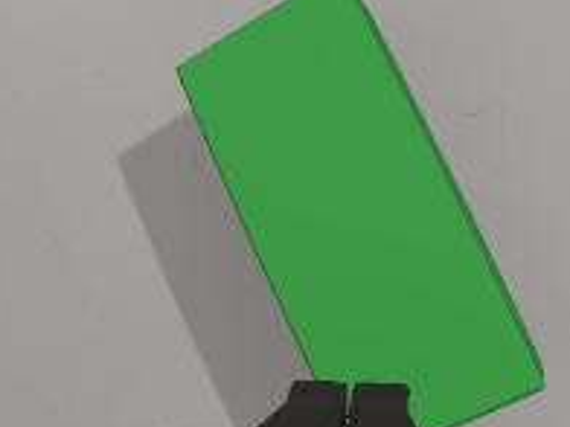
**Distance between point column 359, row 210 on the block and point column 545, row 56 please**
6.7 cm.

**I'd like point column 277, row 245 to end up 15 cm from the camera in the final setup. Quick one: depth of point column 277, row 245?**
15.2 cm.

